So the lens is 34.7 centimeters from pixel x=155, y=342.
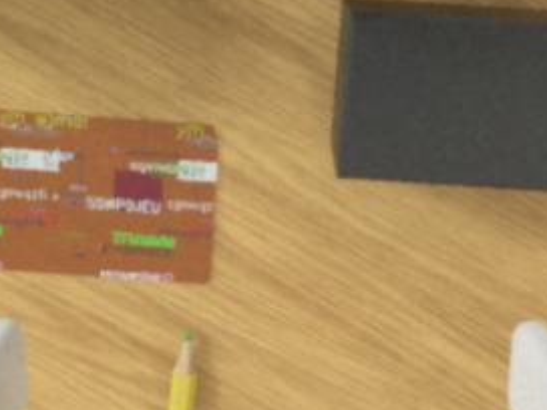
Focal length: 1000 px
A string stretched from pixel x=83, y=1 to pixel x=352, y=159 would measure 10.4 centimeters.
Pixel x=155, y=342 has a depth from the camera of 34.7 centimeters.
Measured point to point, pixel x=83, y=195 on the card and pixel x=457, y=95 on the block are 13.1 centimeters apart.
